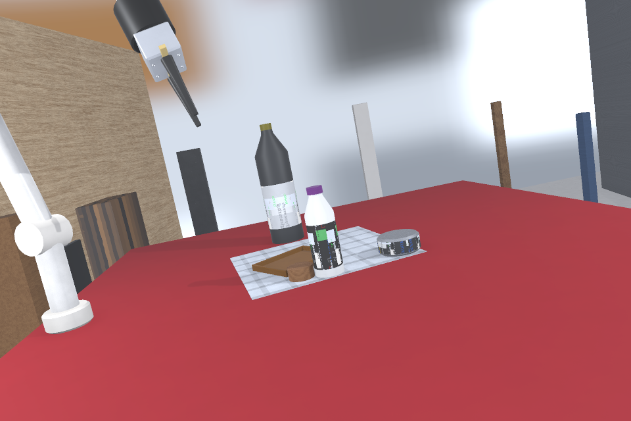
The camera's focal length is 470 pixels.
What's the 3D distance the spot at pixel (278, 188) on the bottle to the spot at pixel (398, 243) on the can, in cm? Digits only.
40.7
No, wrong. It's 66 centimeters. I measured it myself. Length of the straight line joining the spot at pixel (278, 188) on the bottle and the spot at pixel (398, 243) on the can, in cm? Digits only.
66
